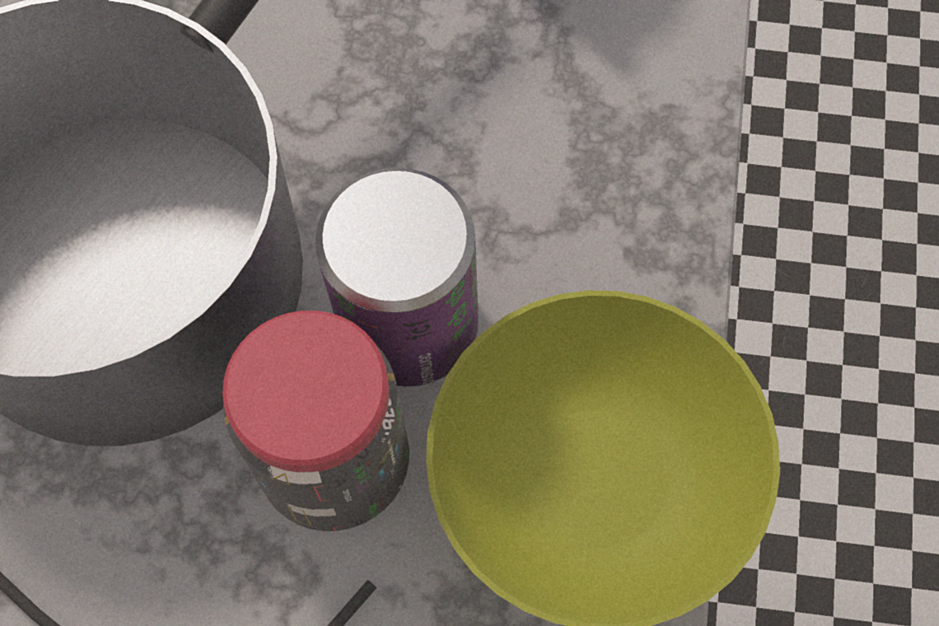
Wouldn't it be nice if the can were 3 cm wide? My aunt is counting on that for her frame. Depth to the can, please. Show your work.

True span ≈ 7.1 cm
Edge pixels: (324, 280), (476, 274)
Span in the image = √((476 - 324)² + (280 - 274)²) = 152 px
Focal length ≈ 1370 px
Depth = focal length · true span / span in the image = 1370 · 7.1 / 152 = 64.0 cm
